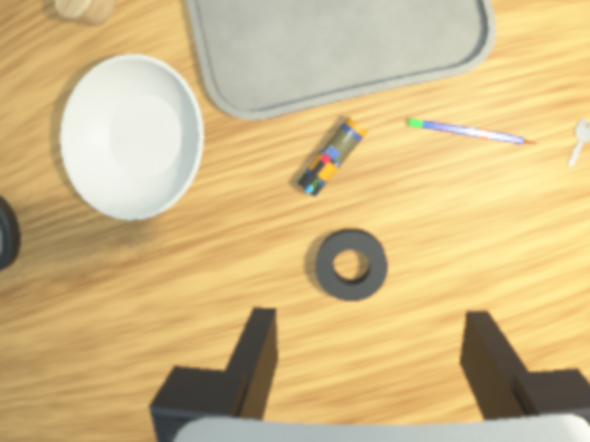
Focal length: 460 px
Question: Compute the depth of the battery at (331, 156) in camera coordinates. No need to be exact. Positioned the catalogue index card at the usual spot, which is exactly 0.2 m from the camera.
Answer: 0.37 m.

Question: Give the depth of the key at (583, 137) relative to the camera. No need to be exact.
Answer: 0.35 m.

